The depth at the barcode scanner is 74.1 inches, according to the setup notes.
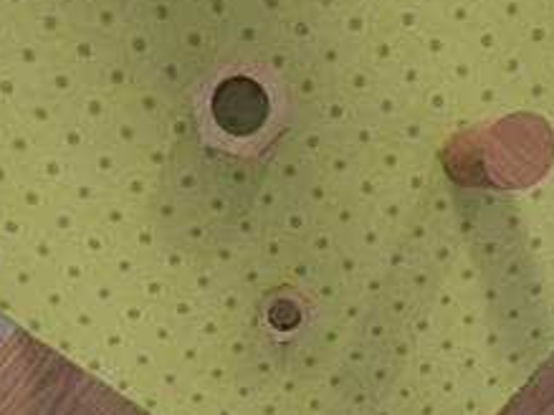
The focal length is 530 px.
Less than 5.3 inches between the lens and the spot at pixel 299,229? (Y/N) N
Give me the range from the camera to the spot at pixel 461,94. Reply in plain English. Around 6.8 inches.
